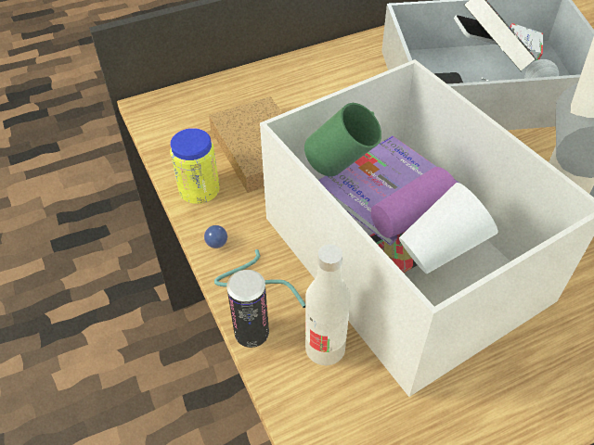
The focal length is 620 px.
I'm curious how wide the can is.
50 millimetres
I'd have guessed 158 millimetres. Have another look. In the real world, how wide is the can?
50 millimetres
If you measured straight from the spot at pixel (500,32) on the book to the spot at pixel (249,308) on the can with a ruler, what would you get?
742 millimetres
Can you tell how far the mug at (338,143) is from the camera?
881 millimetres
